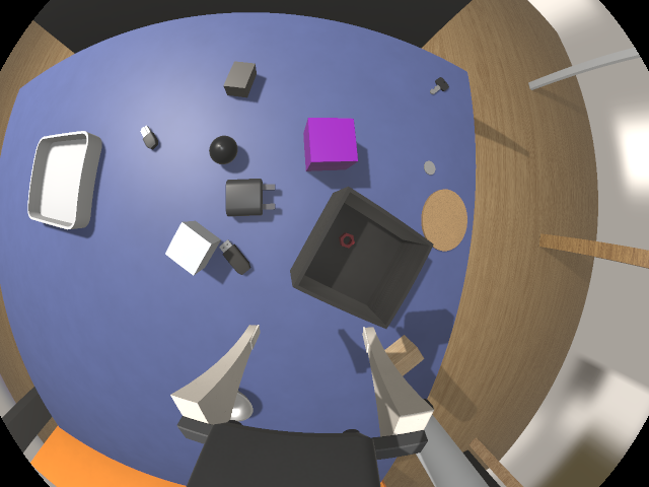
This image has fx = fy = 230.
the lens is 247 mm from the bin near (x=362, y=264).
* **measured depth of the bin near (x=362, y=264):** 247 mm
